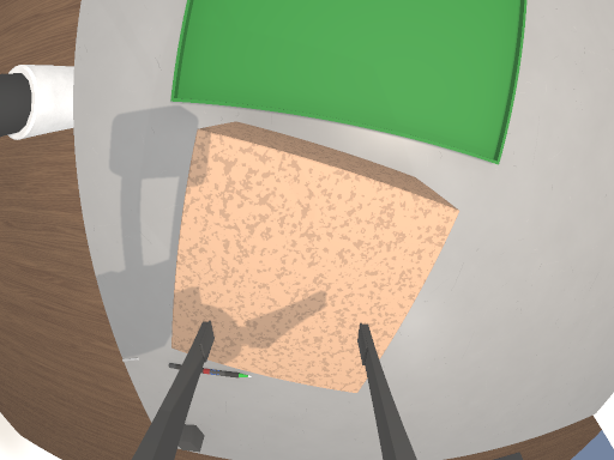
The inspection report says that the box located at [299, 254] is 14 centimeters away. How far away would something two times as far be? Going by the figure you gave, it's 28 centimeters.
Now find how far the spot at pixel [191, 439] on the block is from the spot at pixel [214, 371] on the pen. I get 13.7 centimeters.
